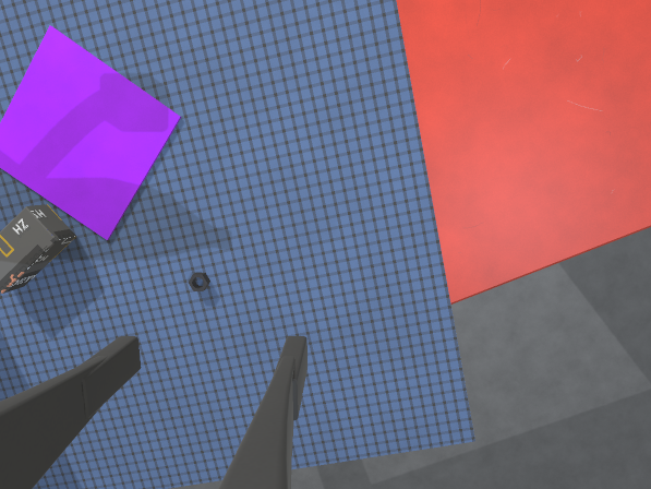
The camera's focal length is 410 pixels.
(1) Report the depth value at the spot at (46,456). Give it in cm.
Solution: 10.3 cm
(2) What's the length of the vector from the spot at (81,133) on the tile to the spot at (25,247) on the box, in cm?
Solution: 9 cm
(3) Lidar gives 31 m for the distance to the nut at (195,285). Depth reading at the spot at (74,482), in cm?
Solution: 35.5 cm
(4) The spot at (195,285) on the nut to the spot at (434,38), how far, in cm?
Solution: 24.3 cm
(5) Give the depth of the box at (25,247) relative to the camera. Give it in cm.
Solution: 30 cm
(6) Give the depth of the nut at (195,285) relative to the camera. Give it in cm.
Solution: It looks closer to 31.4 cm, so I'd double-check that 31 m.
